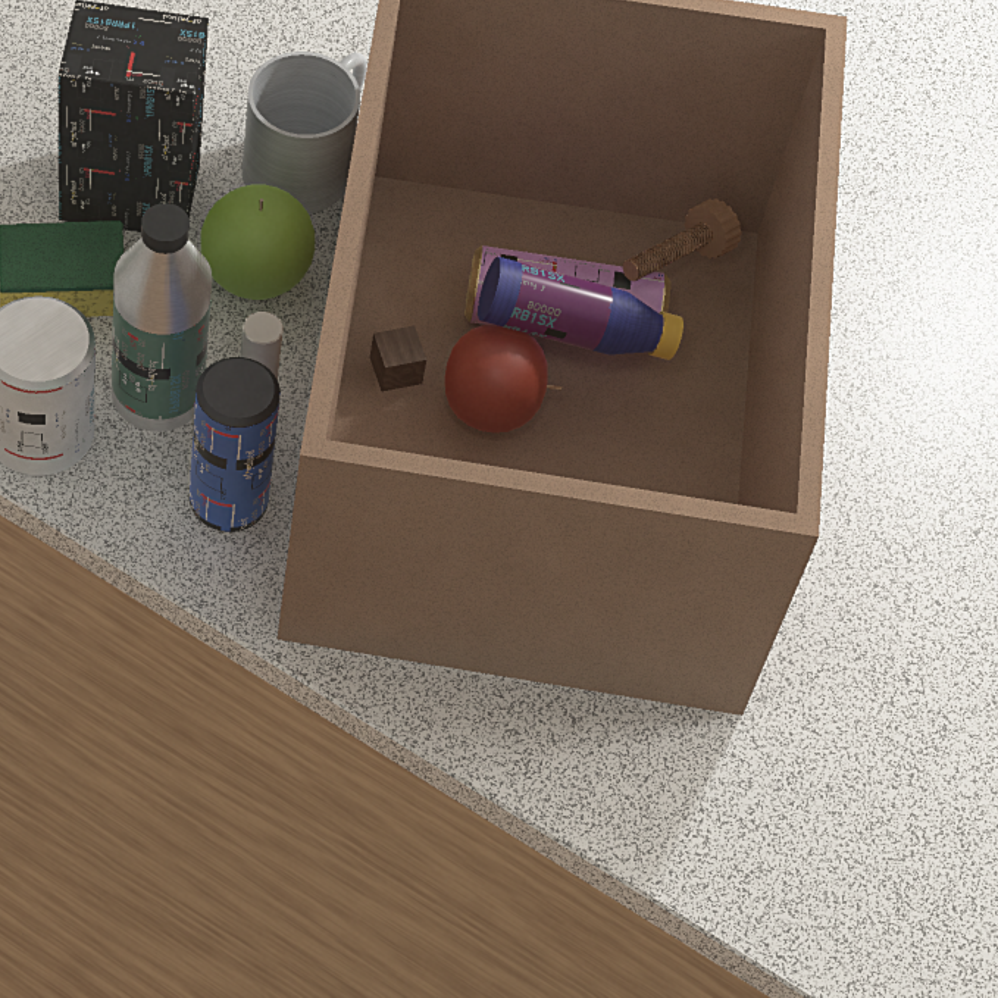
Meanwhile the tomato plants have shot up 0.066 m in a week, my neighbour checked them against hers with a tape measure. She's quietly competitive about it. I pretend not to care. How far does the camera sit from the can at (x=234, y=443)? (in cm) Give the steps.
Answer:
Actual size ≈ 5.2 cm
Opposite edges: (192, 441), (274, 447)
Size in pixels = √((274 - 192)² + (447 - 441)²) = 82 px
Focal length ≈ 2850 px
Depth = focal length × actual size / size in pixels = 2850 × 5.2 / 82 = 180.7 cm
